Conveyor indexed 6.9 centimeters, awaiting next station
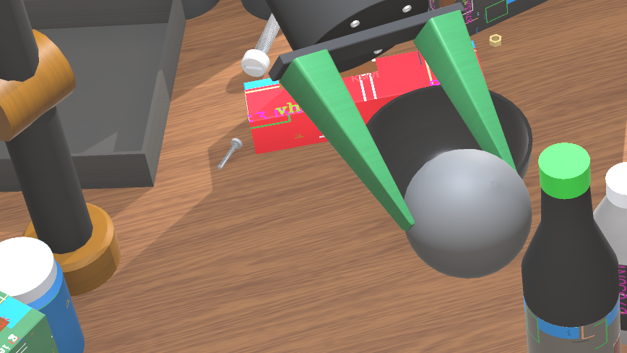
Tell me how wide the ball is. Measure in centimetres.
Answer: 6
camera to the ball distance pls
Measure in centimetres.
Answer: 89.3
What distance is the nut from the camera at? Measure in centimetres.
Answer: 149.2
